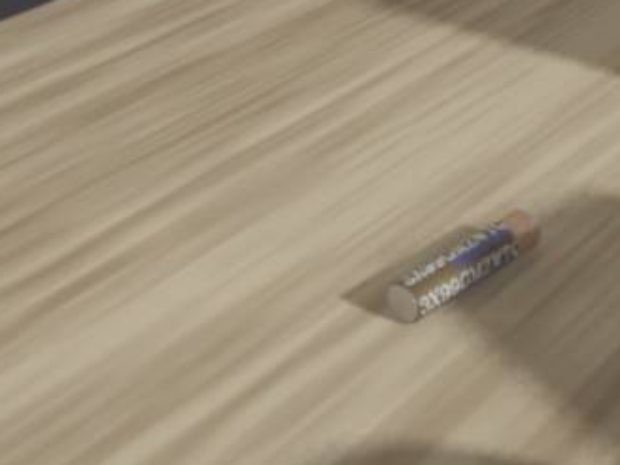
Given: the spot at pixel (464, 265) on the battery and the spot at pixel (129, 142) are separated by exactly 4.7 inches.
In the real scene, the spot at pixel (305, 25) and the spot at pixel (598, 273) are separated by 6.6 inches, point to point.
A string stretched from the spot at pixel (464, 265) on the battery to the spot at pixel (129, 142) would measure 4.7 inches.
